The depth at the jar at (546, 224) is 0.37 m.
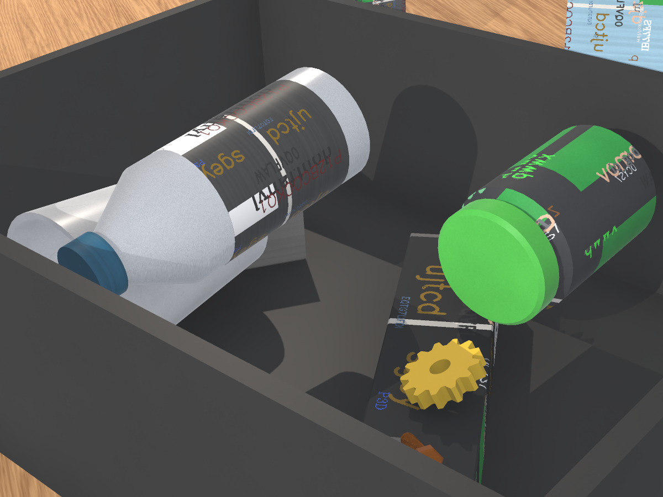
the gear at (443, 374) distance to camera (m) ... 0.349
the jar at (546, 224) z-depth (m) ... 0.37
